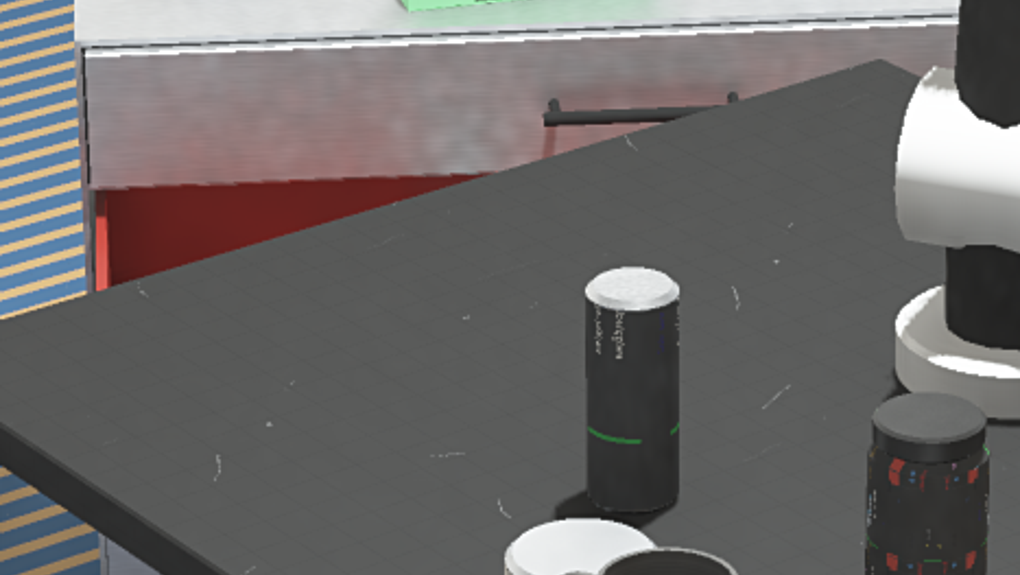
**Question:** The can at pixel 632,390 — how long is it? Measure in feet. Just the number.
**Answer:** 0.5

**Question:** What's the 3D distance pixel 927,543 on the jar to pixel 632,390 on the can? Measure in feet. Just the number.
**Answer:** 0.9

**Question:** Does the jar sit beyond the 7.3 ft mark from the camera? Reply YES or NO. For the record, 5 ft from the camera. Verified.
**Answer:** NO

